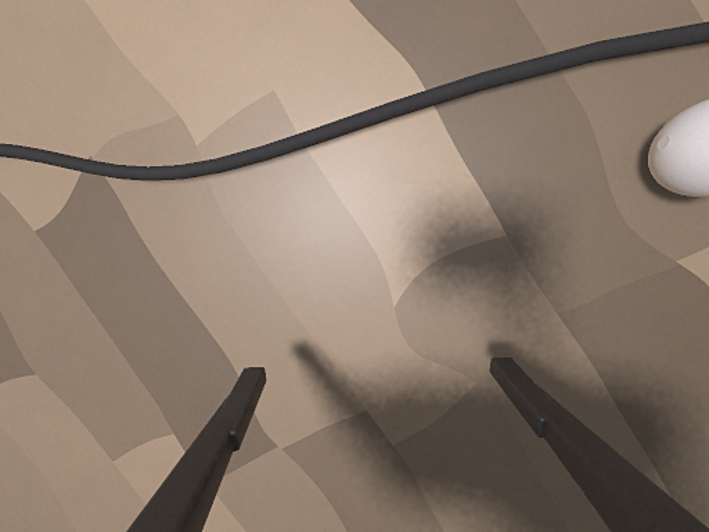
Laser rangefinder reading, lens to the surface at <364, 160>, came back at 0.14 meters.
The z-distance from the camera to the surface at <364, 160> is 0.14 meters.
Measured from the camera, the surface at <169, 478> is 0.072 meters away.
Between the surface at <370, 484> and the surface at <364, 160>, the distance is 0.167 meters.
